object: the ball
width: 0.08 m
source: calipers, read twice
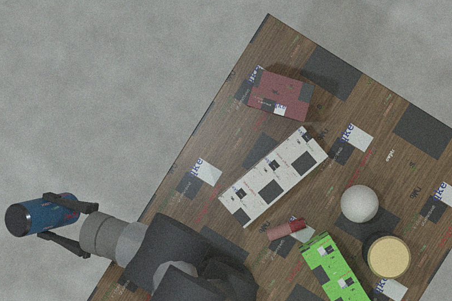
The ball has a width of 0.08 m.
